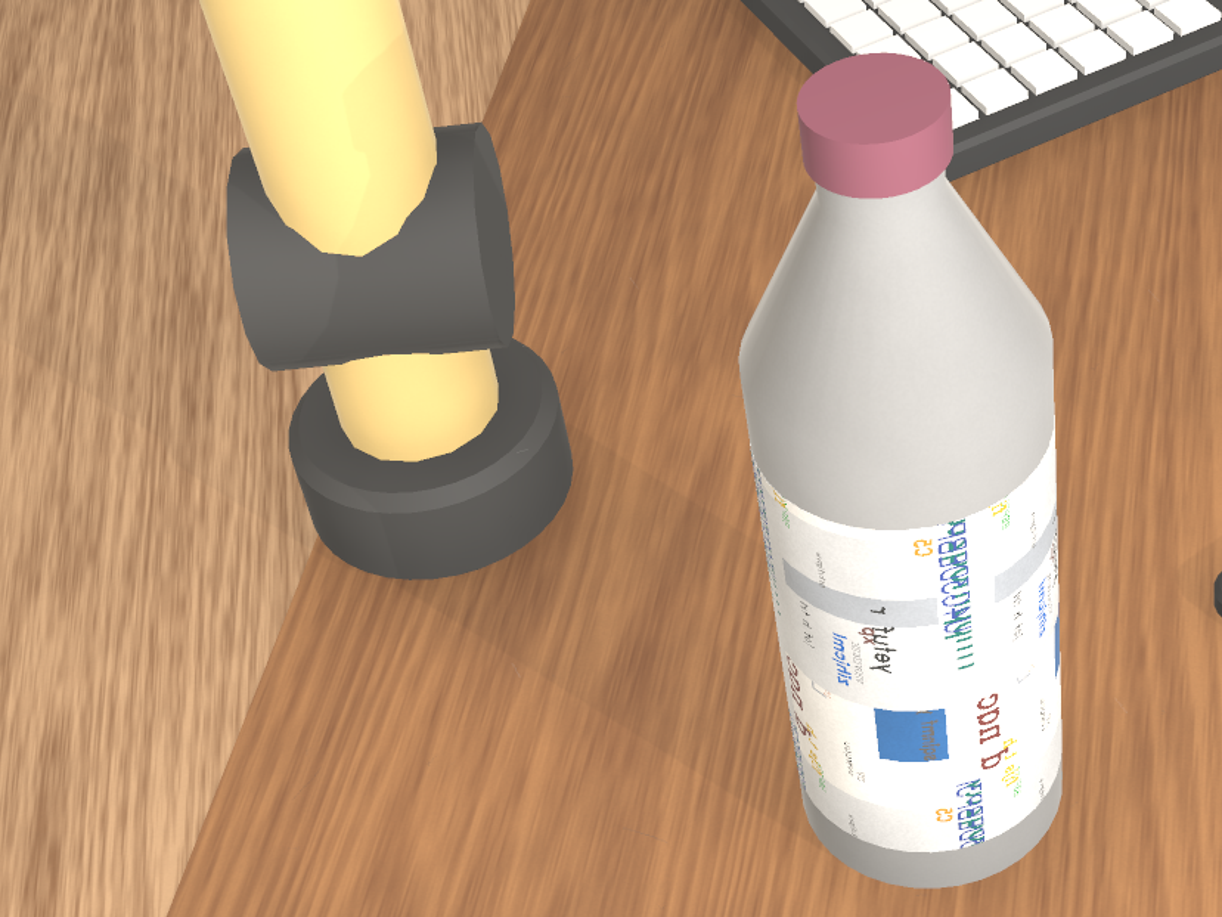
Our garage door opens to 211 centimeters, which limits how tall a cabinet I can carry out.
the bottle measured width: 7 centimeters.
